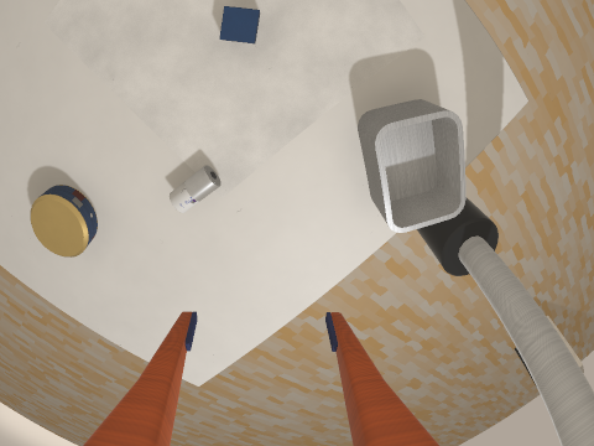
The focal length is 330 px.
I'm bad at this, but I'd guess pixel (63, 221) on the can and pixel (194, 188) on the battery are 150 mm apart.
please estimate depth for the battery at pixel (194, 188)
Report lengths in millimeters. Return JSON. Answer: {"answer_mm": 309}
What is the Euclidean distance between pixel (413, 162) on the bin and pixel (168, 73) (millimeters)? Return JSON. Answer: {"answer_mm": 267}
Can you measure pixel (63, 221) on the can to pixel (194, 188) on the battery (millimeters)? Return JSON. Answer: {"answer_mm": 162}
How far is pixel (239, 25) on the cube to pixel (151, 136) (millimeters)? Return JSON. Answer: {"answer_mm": 144}
